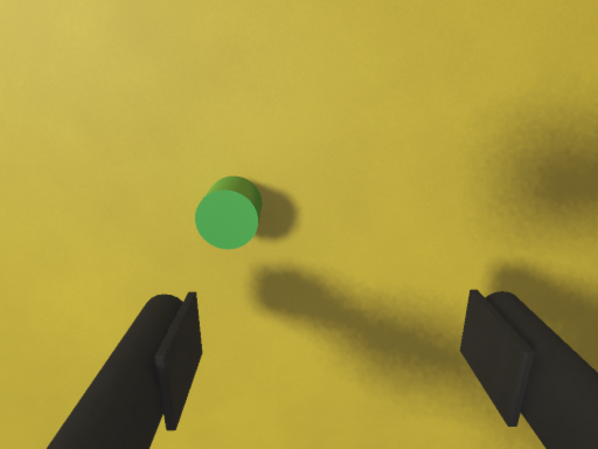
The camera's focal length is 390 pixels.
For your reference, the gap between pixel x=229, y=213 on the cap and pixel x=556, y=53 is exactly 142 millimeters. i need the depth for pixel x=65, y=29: 144 millimeters
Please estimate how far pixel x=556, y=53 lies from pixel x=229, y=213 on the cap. 142 millimeters
